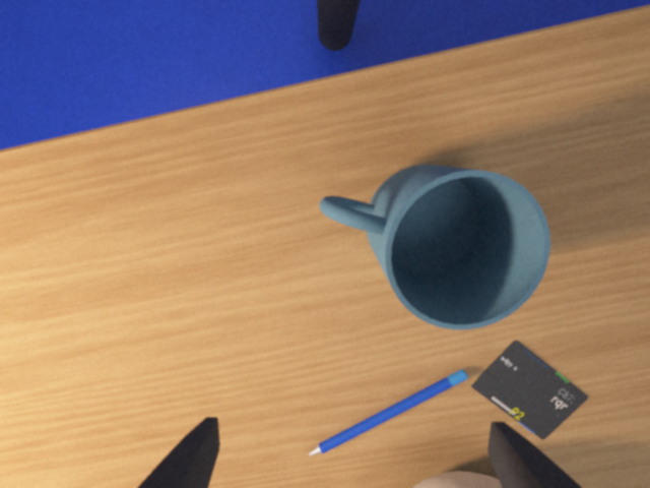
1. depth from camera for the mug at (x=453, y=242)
286 mm
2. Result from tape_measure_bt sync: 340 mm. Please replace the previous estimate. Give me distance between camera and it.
340 mm
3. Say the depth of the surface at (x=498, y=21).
1212 mm
